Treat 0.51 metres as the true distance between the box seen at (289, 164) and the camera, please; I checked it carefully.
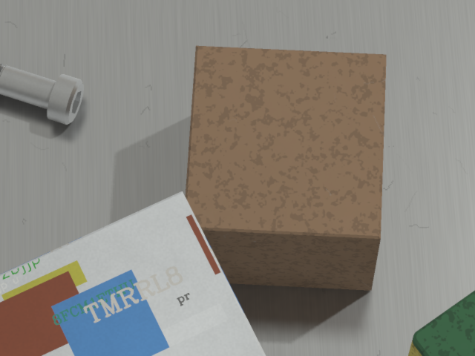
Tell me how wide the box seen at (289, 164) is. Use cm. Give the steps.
Depth = 51.0 cm (your figure)
Edges: (188, 163), (382, 172)
Span in pixels = √((382 − 188)² + (172 − 163)²) = 194 px
Focal length ≈ 1910 px
Physical span = depth × span in pixels / focal length = 51.0 × 194 / 1910 = 5.2 cm
